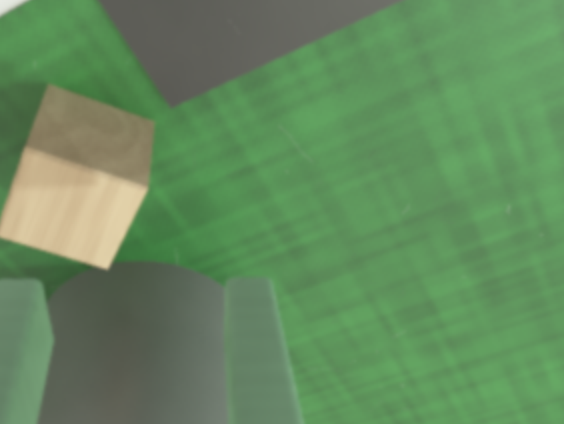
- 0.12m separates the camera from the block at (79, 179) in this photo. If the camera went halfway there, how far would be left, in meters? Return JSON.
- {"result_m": 0.06}
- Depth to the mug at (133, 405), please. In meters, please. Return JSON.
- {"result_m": 0.138}
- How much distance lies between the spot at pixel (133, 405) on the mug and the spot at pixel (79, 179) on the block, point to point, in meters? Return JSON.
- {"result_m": 0.05}
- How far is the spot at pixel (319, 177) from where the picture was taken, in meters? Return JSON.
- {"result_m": 0.156}
